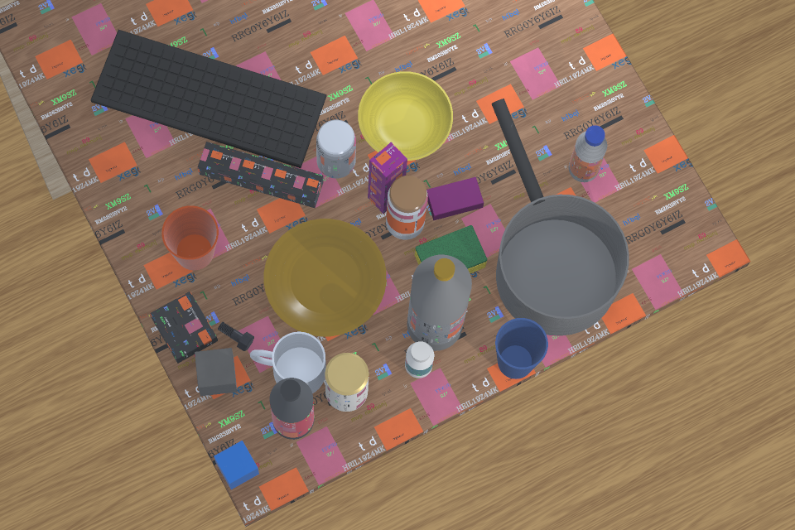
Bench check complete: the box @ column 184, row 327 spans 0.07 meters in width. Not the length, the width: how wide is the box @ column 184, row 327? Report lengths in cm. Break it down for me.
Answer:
Actual size = 7.0 cm, as given
No estimate is needed, so the answer is 7.0 cm.
